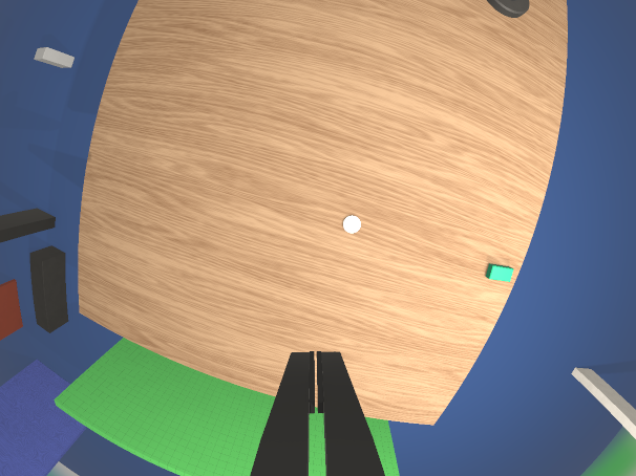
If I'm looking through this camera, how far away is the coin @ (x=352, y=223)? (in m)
0.396
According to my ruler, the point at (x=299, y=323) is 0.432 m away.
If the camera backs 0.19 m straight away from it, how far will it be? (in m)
0.622
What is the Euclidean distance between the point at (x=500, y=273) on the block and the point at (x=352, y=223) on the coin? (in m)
0.245
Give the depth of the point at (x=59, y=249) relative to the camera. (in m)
1.404
